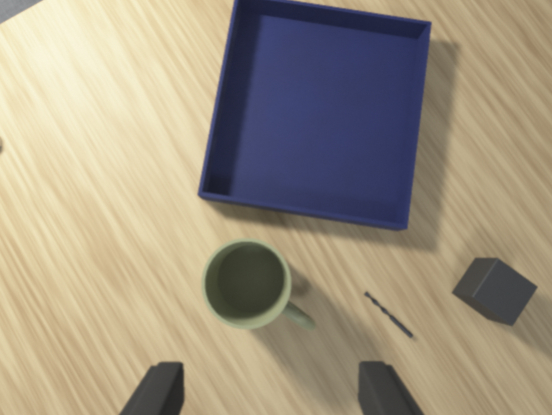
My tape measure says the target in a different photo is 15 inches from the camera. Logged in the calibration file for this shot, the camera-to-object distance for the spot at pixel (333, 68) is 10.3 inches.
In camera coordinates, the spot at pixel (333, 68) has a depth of 10.3 inches.
